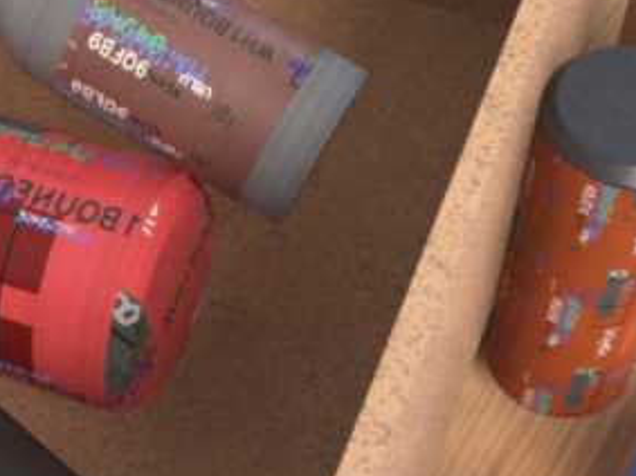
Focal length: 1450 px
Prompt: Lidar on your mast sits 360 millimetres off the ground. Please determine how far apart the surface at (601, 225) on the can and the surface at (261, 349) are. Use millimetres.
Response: 147

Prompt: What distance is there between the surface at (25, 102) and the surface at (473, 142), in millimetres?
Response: 275

